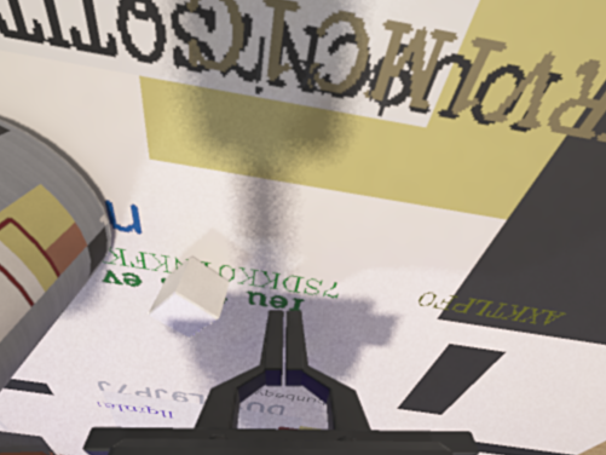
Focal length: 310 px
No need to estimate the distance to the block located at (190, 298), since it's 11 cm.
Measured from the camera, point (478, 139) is 9.2 cm away.
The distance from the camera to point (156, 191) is 10.5 cm.
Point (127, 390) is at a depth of 19.1 cm.
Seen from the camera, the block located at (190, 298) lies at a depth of 11 cm.
